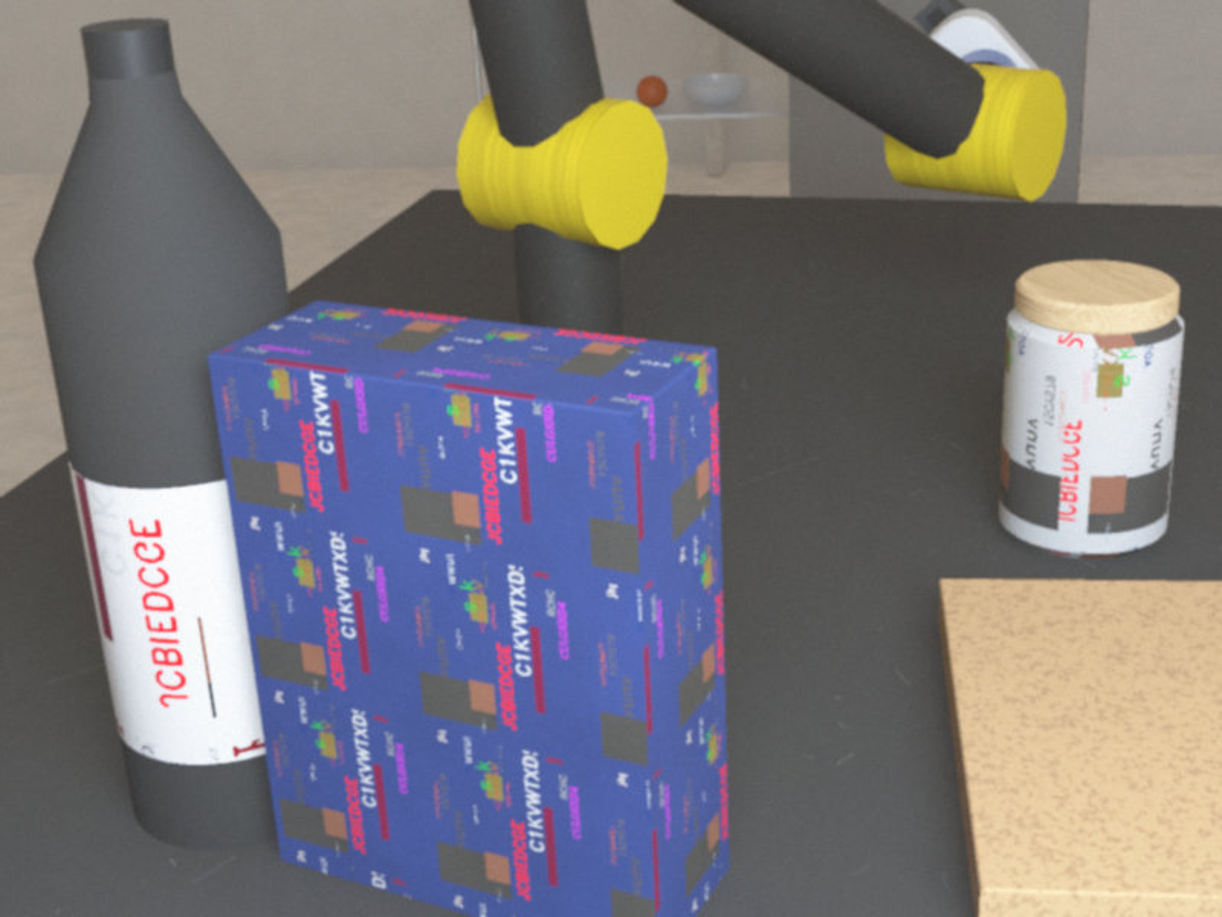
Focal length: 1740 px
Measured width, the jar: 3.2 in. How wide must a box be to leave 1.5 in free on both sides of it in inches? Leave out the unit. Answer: 6.2
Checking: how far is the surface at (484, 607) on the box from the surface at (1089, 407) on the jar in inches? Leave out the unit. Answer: 15.1
